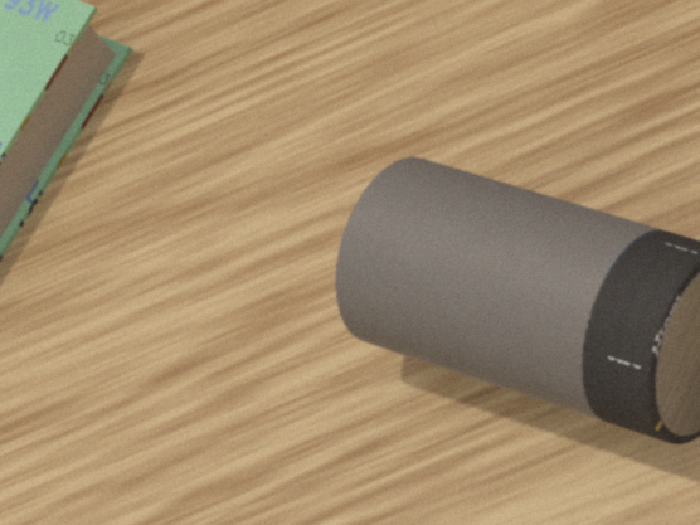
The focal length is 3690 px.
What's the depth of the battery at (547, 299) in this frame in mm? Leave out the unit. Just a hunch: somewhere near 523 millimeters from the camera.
469
